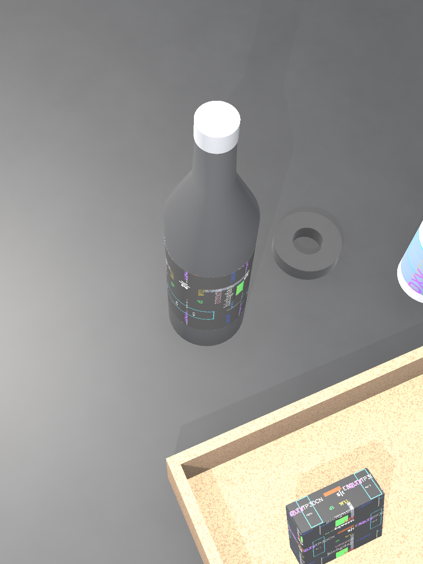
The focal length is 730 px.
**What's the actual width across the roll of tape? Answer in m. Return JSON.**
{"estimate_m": 0.07}

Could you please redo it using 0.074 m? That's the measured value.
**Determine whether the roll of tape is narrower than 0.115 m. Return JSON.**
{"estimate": true}

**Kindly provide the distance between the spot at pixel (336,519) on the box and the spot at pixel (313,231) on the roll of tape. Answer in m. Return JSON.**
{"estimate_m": 0.323}

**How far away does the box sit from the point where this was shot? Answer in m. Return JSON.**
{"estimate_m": 0.614}

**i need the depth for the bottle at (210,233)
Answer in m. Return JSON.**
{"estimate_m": 0.574}

